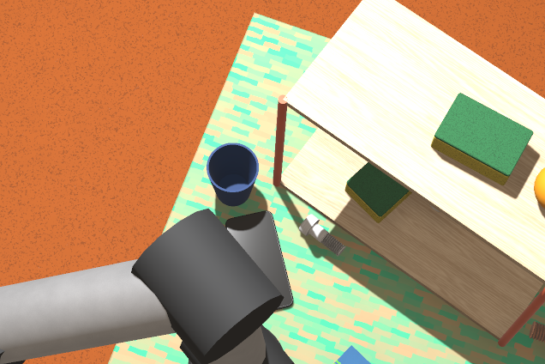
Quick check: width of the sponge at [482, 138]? 0.1 m
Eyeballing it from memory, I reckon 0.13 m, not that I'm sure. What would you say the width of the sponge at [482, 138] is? 0.1 m
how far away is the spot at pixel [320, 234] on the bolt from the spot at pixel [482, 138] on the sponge 0.39 m
